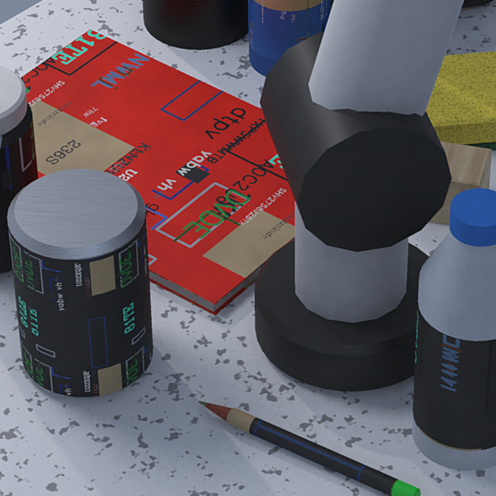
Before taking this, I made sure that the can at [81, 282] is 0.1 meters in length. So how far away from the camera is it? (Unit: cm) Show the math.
True span ≈ 10.0 cm (from the question)
Edge pixels: (71, 169), (95, 397)
Span in the image = √((95 - 71)² + (397 - 169)²) = 229 px
Focal length ≈ 2290 px
Depth = focal length · true span / span in the image = 2290 · 10.0 / 229 = 100.0 cm
